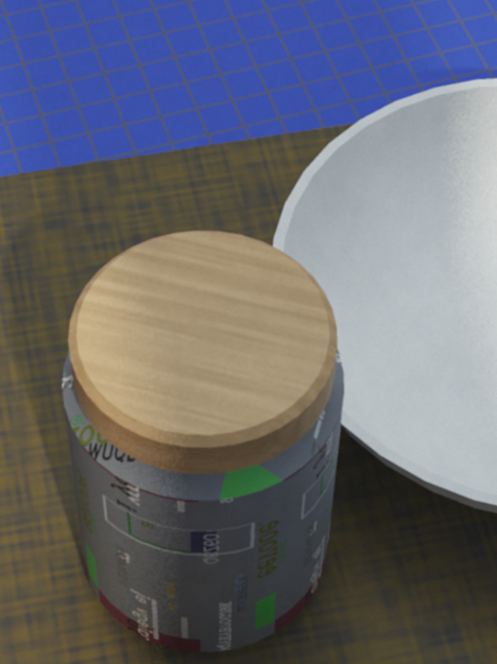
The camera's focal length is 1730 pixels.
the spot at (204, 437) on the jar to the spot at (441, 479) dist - 8.7 cm
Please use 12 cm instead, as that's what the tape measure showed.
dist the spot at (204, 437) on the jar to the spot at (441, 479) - 12 cm
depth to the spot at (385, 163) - 72 cm
